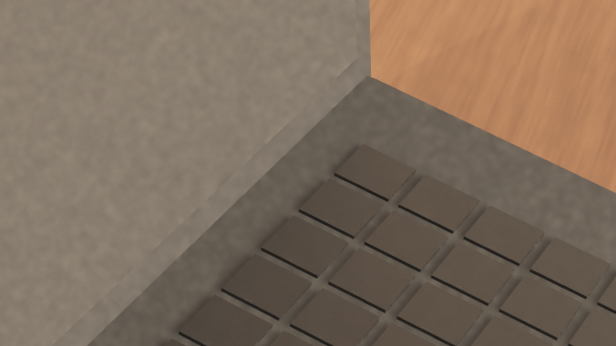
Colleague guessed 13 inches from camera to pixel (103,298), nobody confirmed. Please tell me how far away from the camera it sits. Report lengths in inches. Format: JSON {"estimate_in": 17.7}
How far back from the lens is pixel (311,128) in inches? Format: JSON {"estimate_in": 20.7}
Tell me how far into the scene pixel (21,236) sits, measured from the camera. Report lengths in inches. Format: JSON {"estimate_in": 16.3}
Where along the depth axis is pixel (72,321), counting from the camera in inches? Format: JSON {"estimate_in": 17.3}
